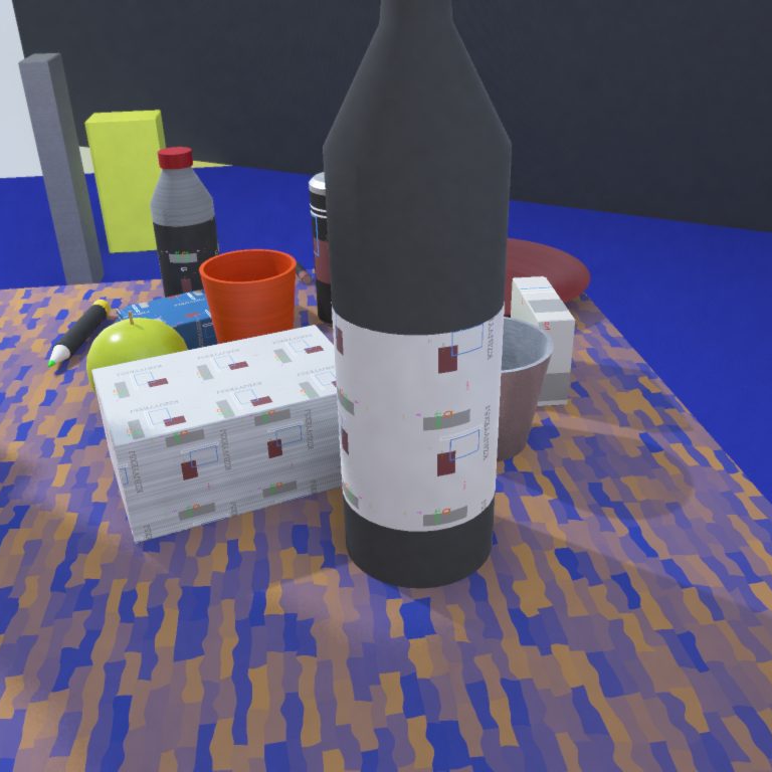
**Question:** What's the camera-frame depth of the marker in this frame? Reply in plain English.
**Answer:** The camera is 0.739 m from the marker.

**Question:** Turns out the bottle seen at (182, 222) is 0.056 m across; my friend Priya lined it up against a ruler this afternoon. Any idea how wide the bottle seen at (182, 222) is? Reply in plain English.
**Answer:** 0.056 m

